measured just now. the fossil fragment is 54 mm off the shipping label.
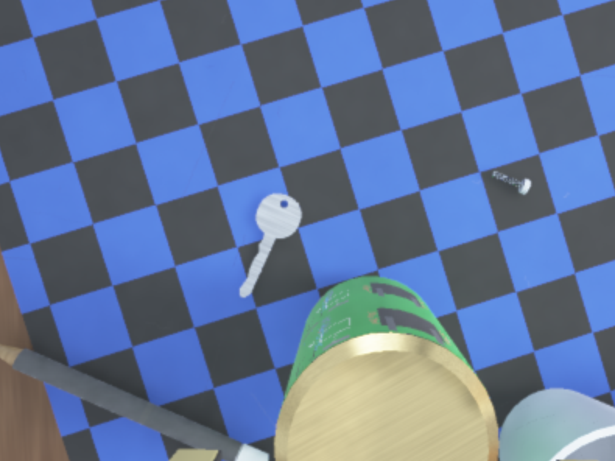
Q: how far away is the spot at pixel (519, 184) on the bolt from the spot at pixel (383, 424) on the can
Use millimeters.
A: 155 mm
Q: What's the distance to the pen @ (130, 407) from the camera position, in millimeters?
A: 295 mm
